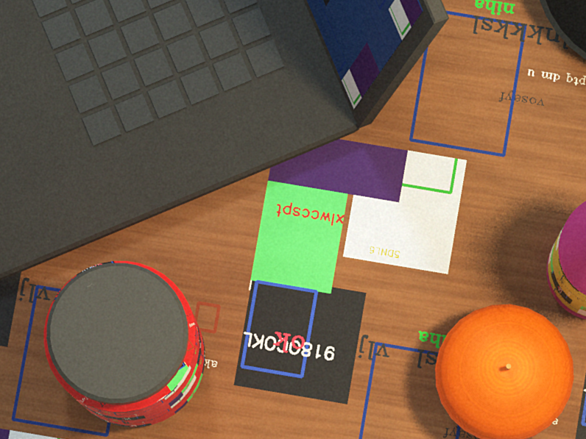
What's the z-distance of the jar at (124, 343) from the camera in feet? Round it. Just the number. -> 5
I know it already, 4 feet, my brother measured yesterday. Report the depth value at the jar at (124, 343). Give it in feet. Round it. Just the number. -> 4
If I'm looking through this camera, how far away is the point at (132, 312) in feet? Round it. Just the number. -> 4
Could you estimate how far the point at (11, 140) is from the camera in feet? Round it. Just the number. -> 4
